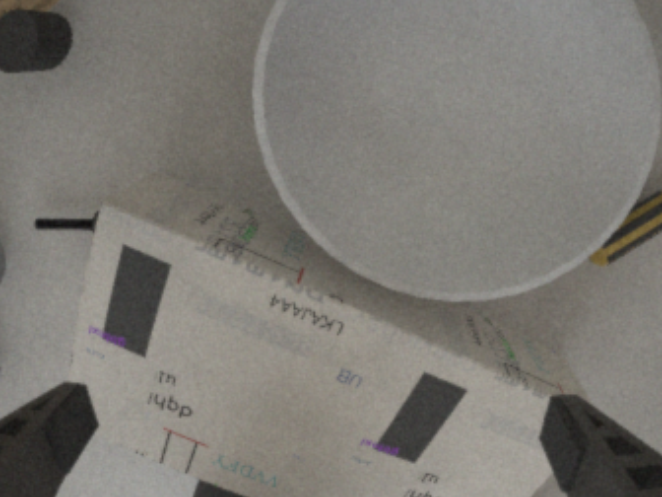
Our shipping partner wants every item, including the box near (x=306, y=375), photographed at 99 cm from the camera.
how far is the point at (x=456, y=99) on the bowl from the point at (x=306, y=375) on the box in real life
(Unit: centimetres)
about 11.1 cm
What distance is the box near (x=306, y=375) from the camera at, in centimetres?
about 16.1 cm
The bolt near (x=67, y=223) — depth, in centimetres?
about 19.2 cm
